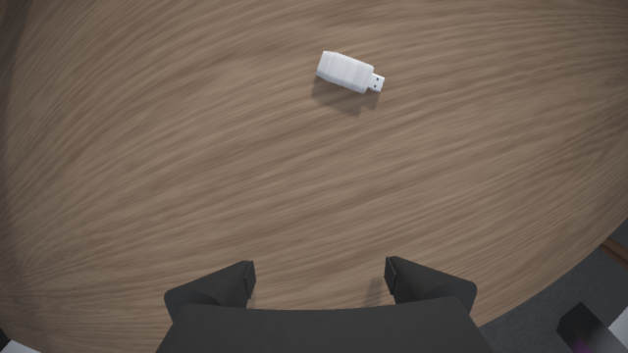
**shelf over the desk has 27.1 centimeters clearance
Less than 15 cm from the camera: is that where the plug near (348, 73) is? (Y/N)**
Y

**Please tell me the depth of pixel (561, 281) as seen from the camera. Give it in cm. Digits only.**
130.4

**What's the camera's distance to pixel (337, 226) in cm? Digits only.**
14.1

